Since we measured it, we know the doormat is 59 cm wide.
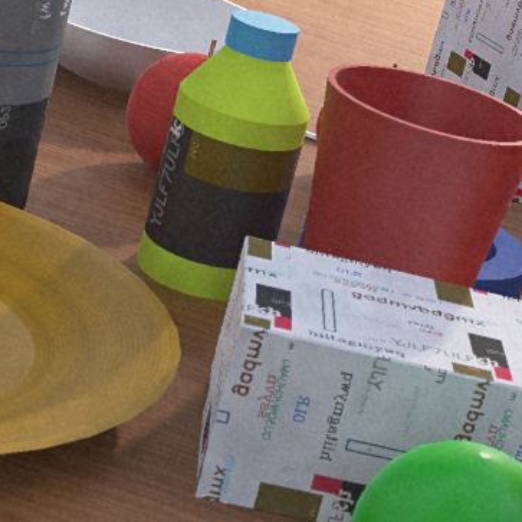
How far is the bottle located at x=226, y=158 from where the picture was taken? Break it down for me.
Real size ≈ 12.5 cm
Edge pixels: (196, 295), (266, 14)
Size in pixels = √((266 - 196)² + (295 - 14)²) = 290 px
Focal length ≈ 1770 px
Distance from the camera = focal length · real size / size in pixels = 1770 · 12.5 / 290 = 76.3 cm
